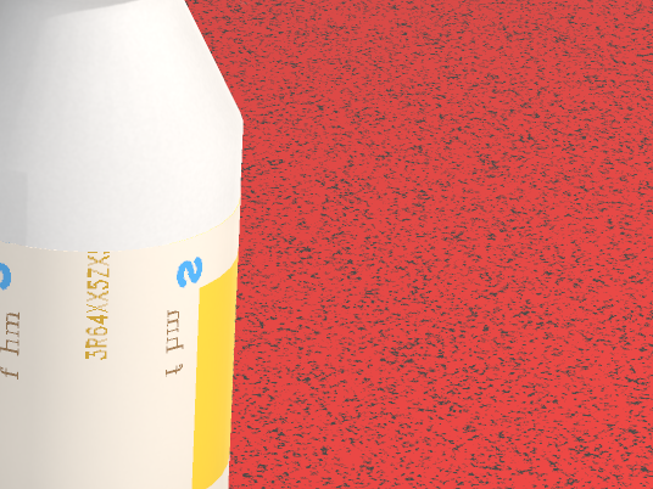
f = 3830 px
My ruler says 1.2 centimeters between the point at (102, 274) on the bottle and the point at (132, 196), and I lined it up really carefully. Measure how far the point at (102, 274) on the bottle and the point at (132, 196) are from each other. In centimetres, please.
1.2 centimeters
